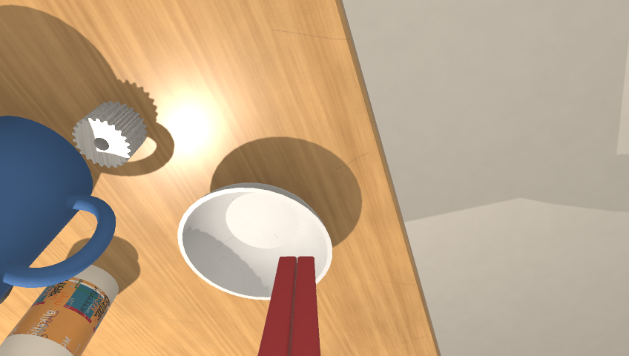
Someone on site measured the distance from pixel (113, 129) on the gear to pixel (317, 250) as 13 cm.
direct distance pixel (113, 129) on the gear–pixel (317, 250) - 13 cm
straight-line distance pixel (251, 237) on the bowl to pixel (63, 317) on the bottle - 13 cm
